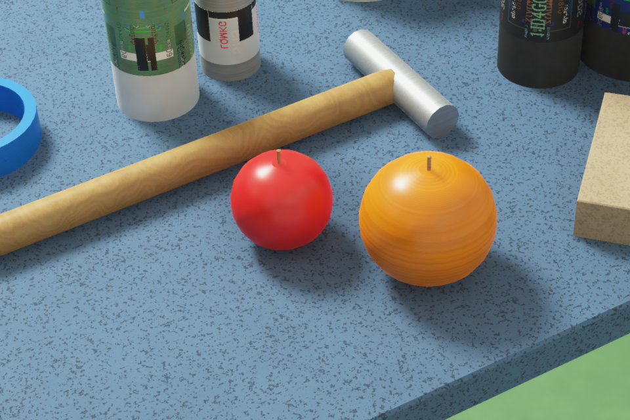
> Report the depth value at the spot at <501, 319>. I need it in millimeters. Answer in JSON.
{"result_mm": 877}
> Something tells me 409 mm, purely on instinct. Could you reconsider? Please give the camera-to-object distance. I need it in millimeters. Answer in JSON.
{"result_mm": 877}
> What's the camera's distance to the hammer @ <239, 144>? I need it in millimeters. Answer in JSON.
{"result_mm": 981}
